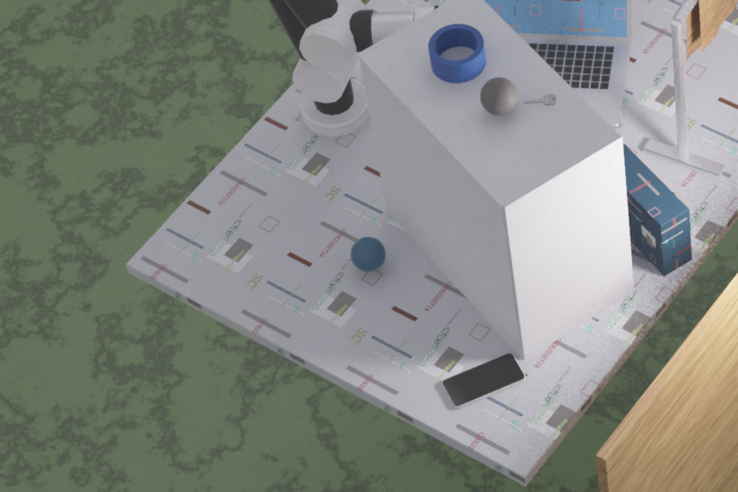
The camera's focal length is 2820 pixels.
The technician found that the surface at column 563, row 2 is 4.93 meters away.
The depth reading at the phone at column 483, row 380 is 4.53 meters.
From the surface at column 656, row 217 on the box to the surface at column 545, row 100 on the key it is 0.31 meters.
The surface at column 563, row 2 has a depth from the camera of 4.93 meters.
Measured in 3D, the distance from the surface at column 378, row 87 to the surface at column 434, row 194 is 0.19 meters.
